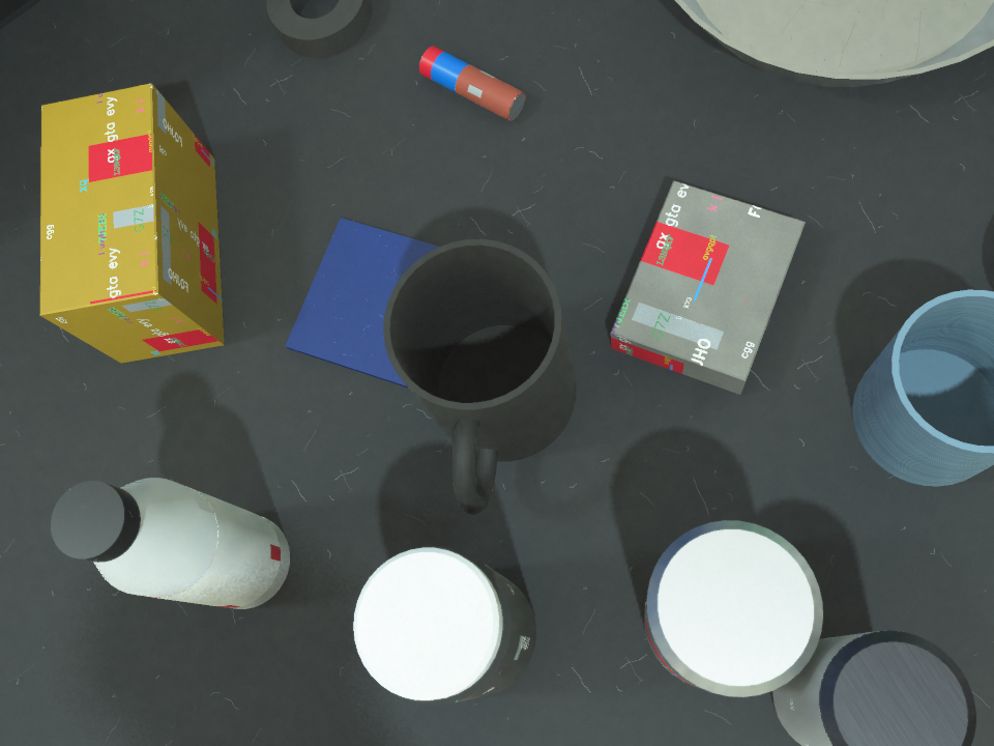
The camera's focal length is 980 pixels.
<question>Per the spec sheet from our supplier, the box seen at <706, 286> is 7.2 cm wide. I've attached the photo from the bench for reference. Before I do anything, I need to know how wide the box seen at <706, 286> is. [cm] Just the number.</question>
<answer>7.2</answer>
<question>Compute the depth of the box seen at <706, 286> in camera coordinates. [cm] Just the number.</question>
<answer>50.9</answer>
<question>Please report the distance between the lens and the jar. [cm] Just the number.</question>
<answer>37.6</answer>
